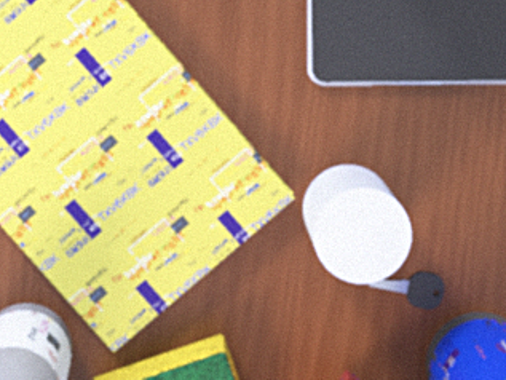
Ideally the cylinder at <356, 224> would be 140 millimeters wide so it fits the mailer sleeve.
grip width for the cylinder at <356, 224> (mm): 53
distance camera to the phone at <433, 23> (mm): 878
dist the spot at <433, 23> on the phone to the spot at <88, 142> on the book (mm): 222
